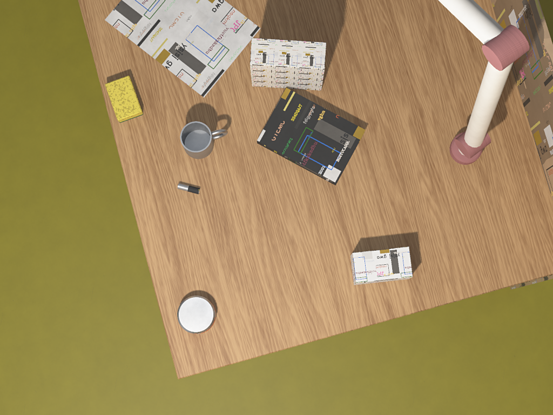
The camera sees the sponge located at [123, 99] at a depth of 2.59 metres.
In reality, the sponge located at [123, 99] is 0.06 metres wide.
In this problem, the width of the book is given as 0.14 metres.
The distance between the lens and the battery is 2.51 metres.
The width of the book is 0.14 metres.
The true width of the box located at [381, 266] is 0.07 metres.
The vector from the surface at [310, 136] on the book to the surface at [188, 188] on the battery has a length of 0.29 metres.
